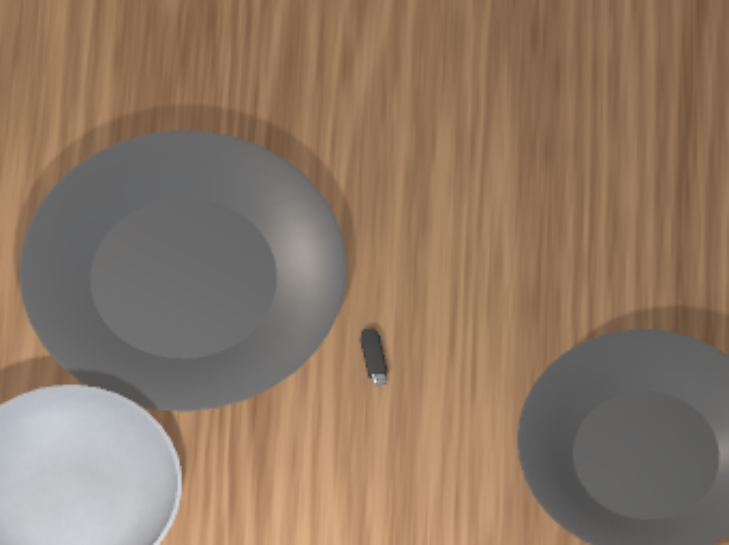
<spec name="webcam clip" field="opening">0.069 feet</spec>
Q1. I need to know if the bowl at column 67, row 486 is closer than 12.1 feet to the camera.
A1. yes

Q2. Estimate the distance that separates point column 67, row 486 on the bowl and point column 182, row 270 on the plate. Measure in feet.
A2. 0.6 feet

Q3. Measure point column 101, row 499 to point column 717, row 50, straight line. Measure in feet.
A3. 1.7 feet

